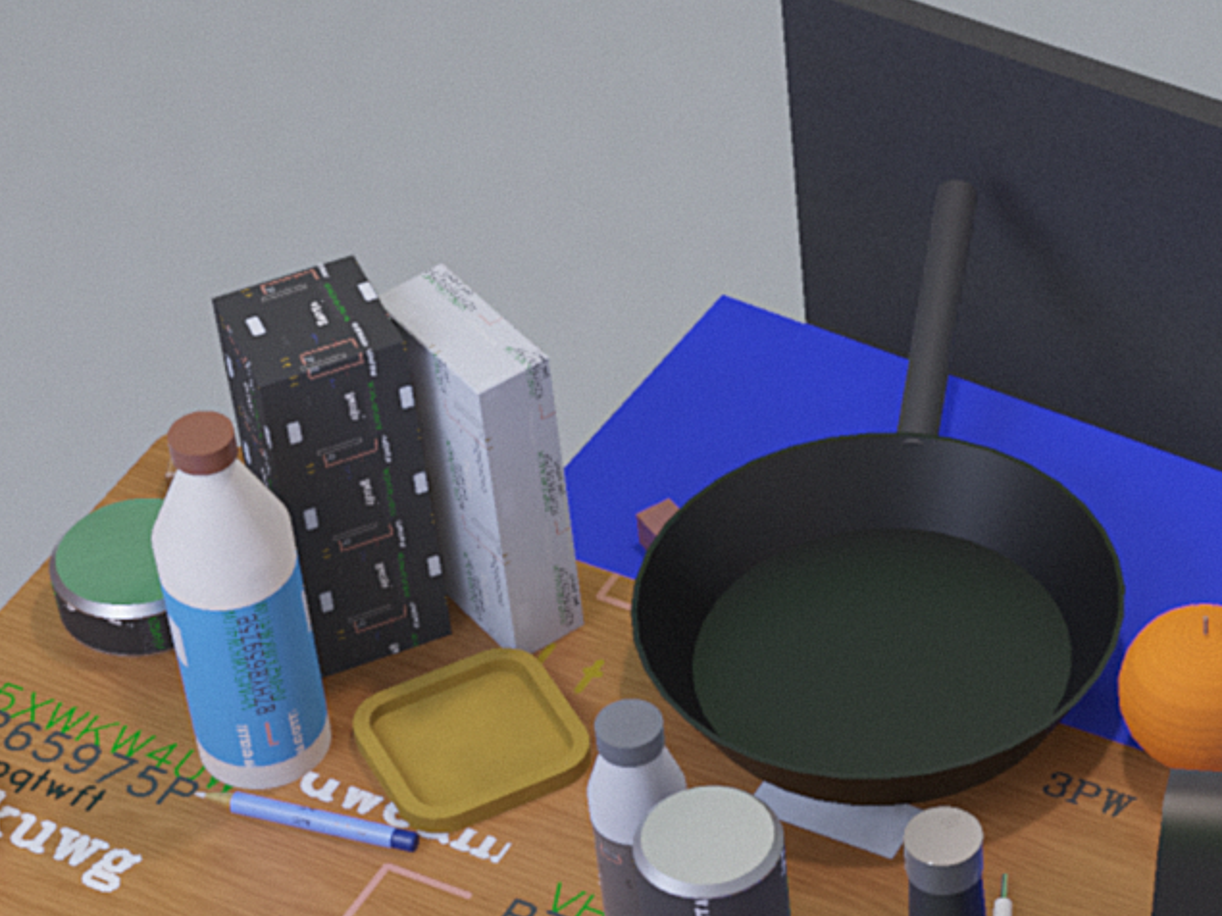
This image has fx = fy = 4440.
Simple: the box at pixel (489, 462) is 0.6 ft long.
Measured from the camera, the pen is 6.5 ft away.
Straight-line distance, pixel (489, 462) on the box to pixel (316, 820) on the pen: 0.6 ft.
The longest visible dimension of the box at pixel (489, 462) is 0.6 ft.
